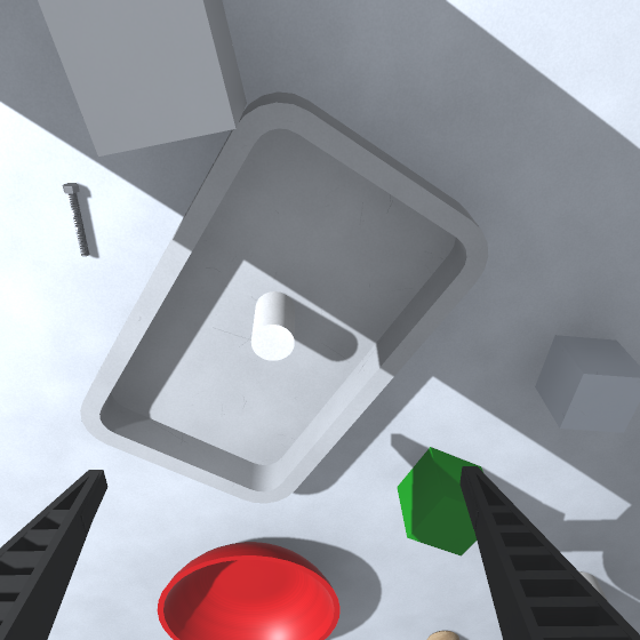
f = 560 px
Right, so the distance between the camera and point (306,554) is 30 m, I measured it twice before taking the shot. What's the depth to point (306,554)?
That 30 m doesn't fit this picture. I'd estimate 30 cm.
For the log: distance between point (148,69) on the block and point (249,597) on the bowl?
About 27.4 cm
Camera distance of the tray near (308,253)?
About 20.7 cm
